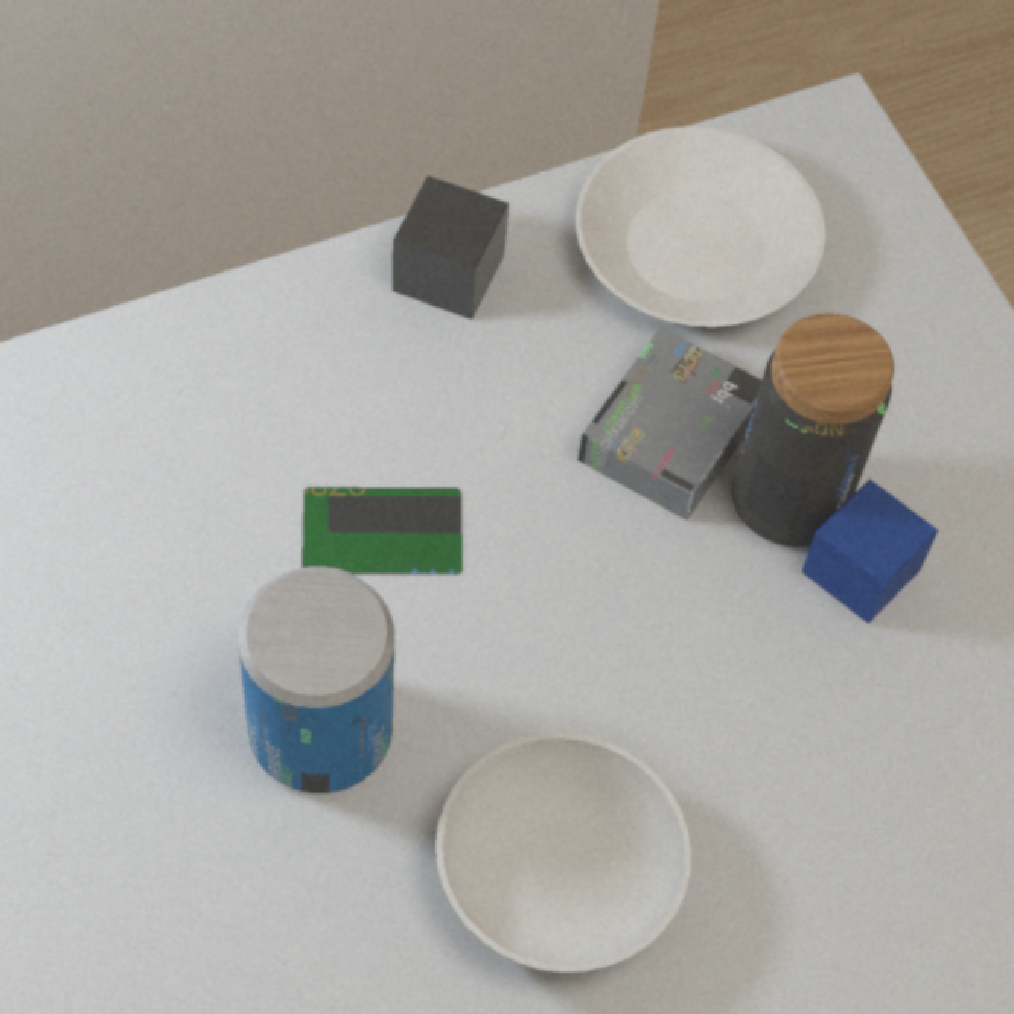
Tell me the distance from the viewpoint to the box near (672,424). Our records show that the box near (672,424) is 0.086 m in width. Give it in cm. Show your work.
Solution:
Actual size ≈ 8.6 cm (your figure)
Opposite edges: (615, 390), (731, 454)
Size in pixels = √((731 - 615)² + (454 - 390)²) = 132 px
Focal length ≈ 2200 px
Depth = focal length · actual size / size in pixels = 2200 · 8.6 / 132 = 143.3 cm
